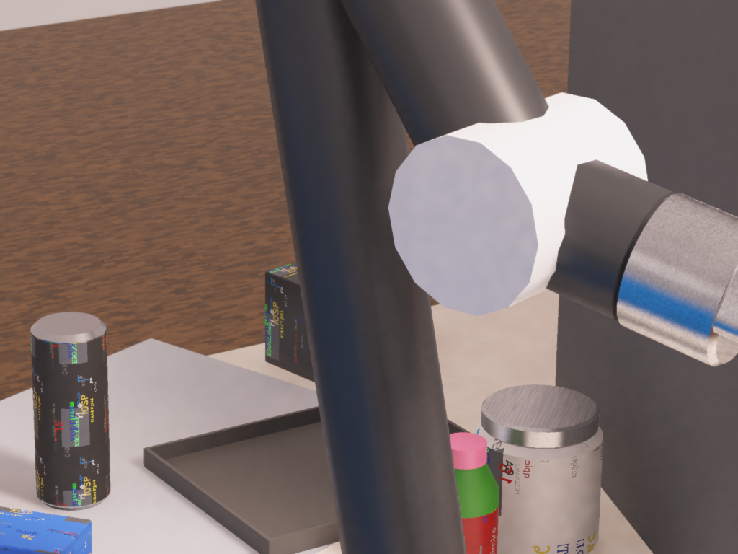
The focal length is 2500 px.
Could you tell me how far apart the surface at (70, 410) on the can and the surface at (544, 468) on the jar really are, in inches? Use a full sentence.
The Euclidean distance from the surface at (70, 410) on the can to the surface at (544, 468) on the jar measures 13.2 inches.
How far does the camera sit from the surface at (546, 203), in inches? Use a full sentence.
The range from the camera to the surface at (546, 203) is 45.3 inches.
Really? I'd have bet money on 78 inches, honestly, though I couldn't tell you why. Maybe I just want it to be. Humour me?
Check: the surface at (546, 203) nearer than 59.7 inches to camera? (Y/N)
Y.
